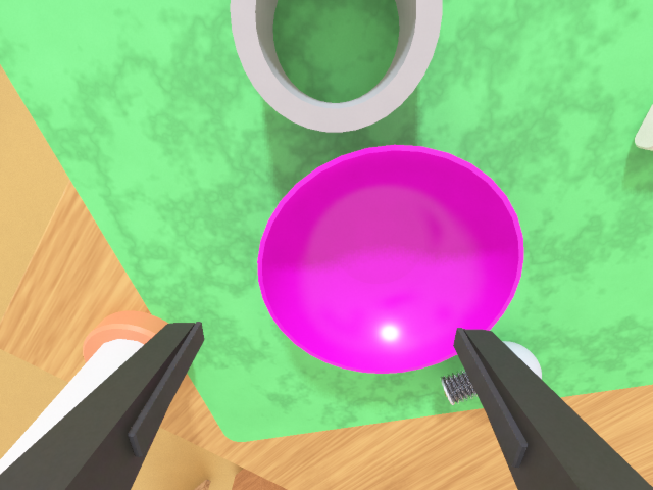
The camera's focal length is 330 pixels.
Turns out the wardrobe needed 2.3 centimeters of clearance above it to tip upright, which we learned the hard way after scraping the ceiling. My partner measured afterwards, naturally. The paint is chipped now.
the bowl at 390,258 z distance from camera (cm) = 26.3
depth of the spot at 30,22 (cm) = 20.3
